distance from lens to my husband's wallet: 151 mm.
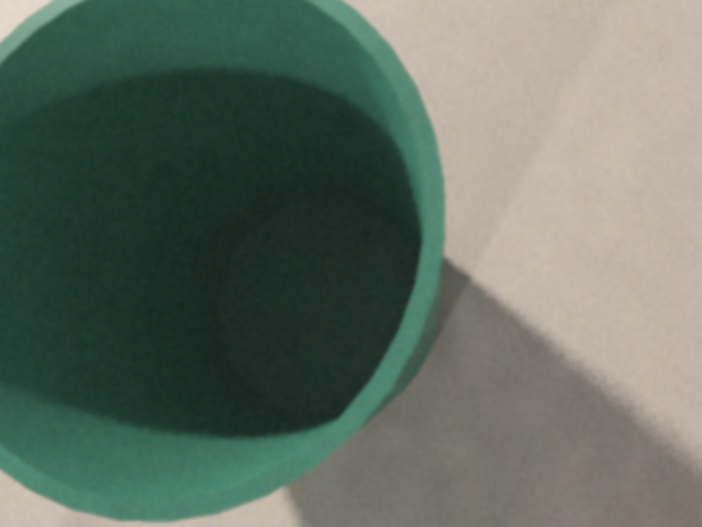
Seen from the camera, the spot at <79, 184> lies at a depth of 162 mm.
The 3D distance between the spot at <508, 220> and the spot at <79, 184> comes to 104 mm.
